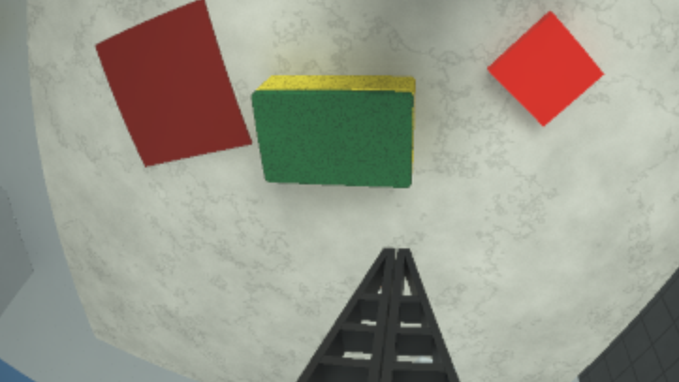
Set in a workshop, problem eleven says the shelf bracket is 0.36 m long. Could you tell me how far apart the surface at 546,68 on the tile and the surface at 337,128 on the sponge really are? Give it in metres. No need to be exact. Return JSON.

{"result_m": 0.13}

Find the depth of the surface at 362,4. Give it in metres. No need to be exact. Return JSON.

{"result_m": 0.24}

